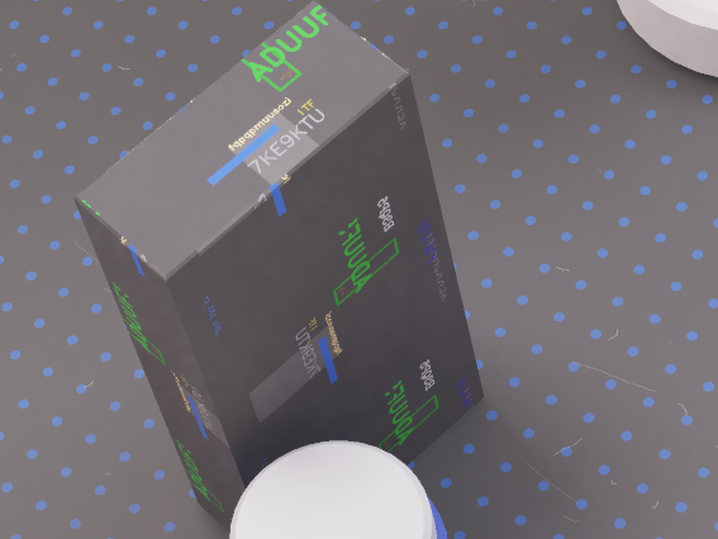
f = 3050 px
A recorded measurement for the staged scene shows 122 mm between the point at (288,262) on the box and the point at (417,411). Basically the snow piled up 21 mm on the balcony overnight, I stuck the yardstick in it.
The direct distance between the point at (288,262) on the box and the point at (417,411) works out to 122 mm.
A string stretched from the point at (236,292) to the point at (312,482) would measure 63 mm.
